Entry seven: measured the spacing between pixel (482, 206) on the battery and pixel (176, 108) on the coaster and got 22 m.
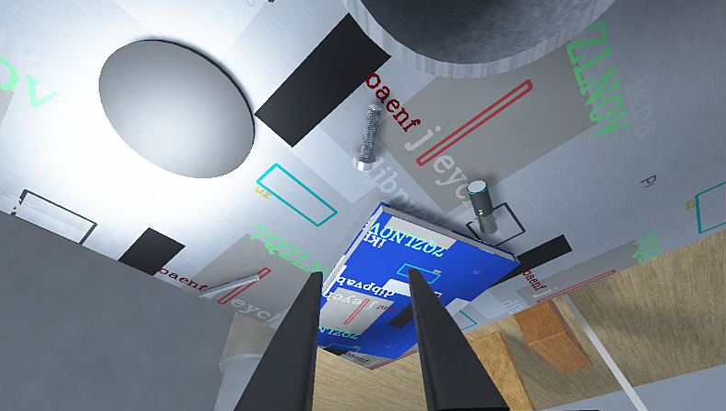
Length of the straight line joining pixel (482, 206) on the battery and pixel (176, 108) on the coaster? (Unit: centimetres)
It looks closer to 21.8 centimetres, so I'd double-check that 22 m.
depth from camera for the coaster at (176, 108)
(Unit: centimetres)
17.1 centimetres
